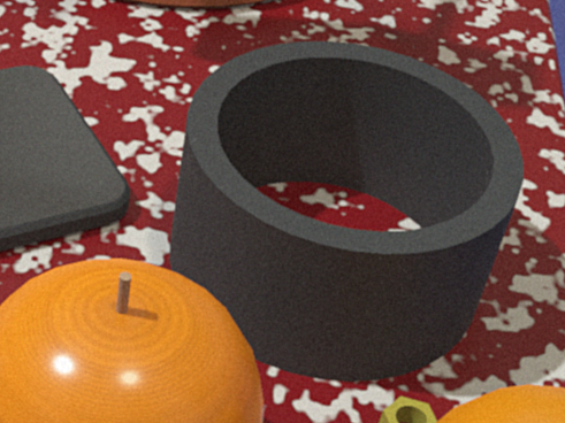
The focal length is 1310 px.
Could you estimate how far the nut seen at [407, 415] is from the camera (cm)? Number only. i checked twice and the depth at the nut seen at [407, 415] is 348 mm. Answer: 34.8
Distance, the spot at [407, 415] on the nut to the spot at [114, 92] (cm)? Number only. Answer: 16
